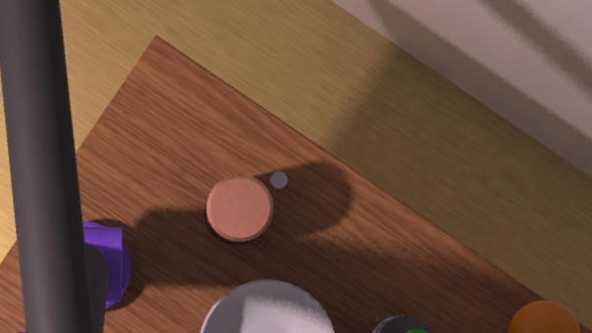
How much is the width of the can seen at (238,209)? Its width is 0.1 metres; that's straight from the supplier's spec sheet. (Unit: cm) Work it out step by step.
True size ≈ 10.0 cm (given)
Answer: 10.0 cm
